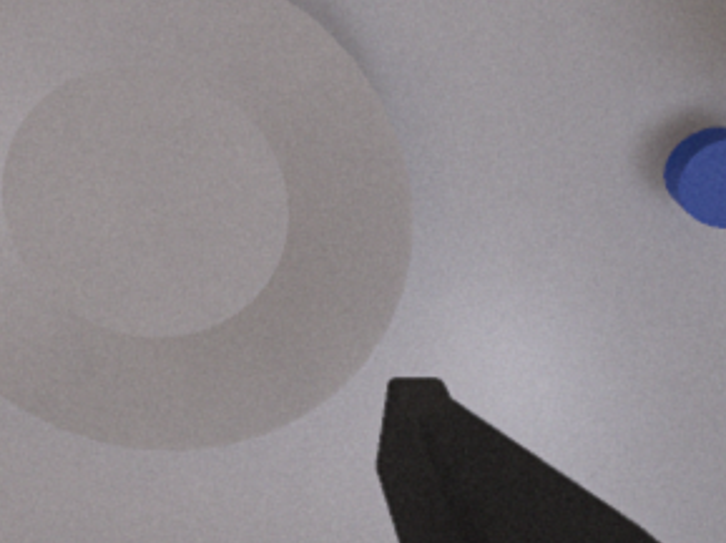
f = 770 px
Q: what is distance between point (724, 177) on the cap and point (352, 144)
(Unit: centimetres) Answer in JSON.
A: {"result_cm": 10.8}
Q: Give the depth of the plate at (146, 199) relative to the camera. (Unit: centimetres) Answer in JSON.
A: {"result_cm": 26.1}
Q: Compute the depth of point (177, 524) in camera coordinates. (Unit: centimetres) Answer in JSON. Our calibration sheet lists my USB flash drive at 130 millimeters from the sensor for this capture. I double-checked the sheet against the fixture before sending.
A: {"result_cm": 33.4}
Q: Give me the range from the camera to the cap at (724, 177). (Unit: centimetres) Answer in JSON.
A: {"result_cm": 25.8}
